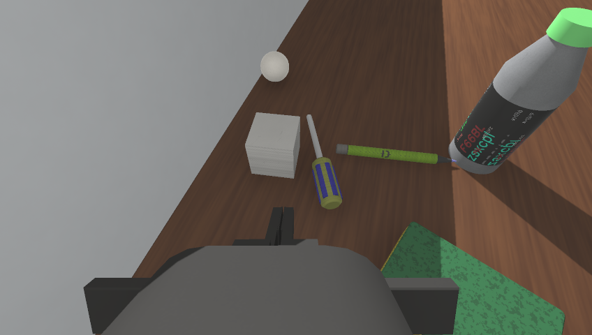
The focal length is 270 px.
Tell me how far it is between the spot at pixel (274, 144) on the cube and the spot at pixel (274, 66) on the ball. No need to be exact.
0.15 m

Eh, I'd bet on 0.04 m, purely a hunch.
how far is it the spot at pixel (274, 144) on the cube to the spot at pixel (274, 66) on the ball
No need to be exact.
0.15 m

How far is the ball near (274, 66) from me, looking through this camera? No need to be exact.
0.35 m

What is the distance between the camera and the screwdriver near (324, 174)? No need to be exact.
0.26 m

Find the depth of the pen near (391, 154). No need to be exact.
0.29 m

